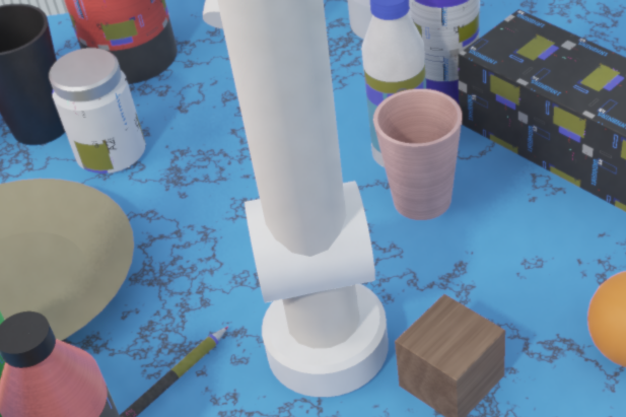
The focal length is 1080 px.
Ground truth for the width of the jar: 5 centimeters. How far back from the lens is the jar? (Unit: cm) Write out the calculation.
Real span: about 5.0 cm (your figure)
Edges: (62, 122), (131, 99)
Span in pixels = sqrt((131 - 62)^2 + (122 - 99)^2) = 73 px
Depth = focal length * real span / span in pixels = 1080 * 5.0 / 73 = 74.0 cm
